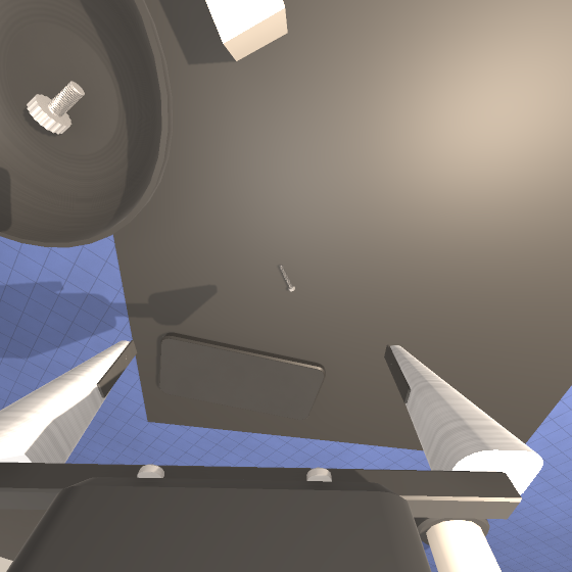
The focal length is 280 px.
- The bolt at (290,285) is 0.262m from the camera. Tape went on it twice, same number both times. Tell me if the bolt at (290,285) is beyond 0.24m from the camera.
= yes
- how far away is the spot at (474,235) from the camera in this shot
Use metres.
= 0.238
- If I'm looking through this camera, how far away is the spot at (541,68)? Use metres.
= 0.186
